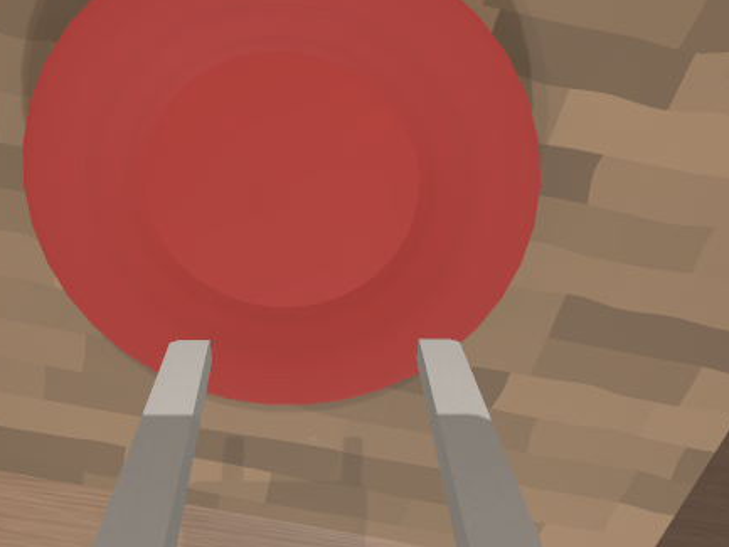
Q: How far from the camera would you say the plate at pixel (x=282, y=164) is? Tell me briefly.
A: Looks like 23.2 centimeters.
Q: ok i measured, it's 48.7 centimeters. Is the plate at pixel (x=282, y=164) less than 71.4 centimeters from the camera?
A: yes
